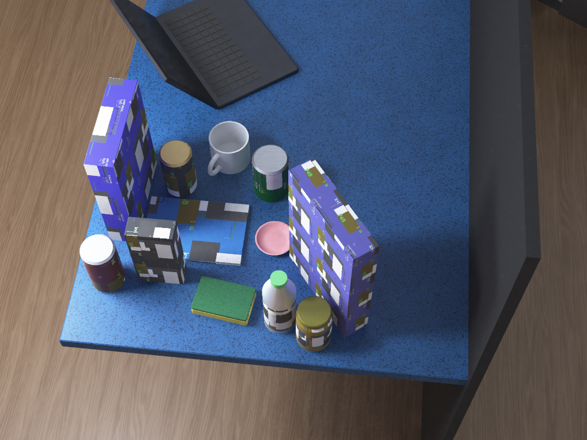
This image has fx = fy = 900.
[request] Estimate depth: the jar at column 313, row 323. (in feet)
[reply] 5.3
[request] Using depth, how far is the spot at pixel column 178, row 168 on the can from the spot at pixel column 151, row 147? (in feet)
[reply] 0.4
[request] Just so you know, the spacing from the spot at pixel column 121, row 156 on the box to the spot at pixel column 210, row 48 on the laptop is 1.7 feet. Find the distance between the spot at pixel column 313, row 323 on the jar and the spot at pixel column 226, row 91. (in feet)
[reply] 2.1
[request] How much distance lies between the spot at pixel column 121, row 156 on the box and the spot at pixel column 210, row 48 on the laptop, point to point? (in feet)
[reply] 1.7
